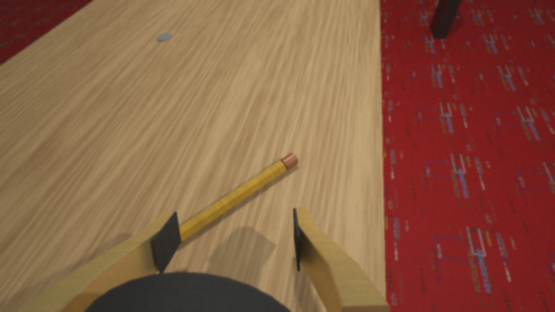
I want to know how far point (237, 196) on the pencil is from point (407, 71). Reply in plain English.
Just about 157 centimeters.

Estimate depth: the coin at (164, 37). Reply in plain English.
About 34.2 centimeters from the camera.

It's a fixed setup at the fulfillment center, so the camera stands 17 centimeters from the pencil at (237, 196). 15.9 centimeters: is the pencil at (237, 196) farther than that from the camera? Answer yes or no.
Yes.

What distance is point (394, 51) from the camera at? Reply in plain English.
The depth is 155 centimeters.

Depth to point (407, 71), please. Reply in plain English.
142.3 centimeters.

